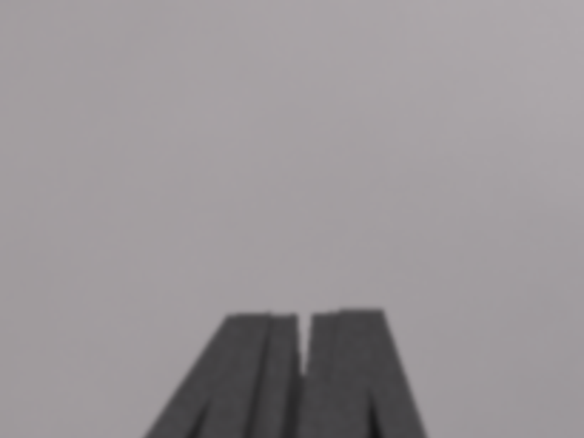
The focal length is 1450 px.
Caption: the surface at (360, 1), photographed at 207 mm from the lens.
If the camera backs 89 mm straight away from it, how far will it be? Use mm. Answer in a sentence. That comes to 296 mm.
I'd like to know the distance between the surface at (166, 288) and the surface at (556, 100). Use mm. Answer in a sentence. I get 63 mm.
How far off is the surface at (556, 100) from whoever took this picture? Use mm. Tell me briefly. 199 mm from the camera.
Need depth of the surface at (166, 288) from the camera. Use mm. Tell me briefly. Depth: 215 mm.
